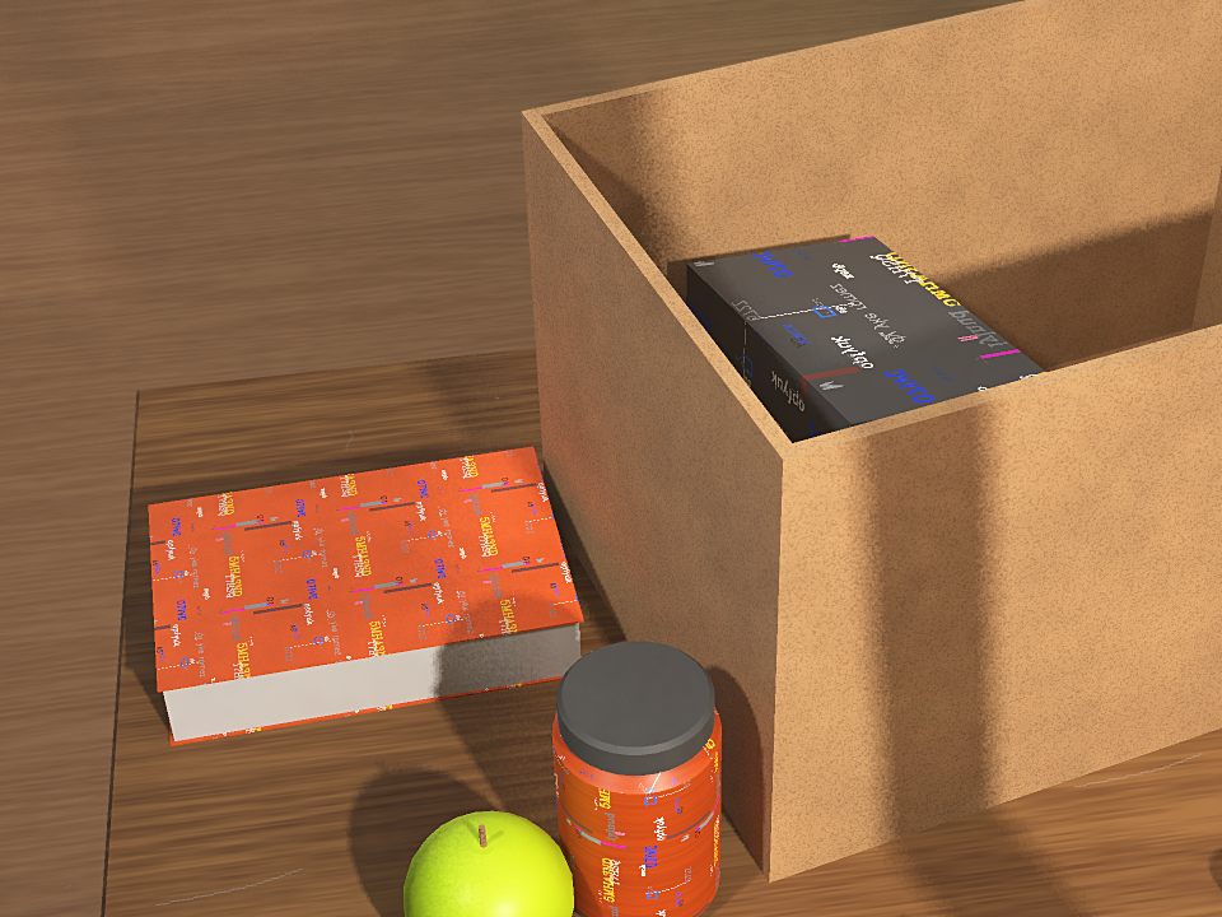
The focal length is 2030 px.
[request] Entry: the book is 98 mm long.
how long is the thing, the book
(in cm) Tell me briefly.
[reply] 9.8 cm end to end.
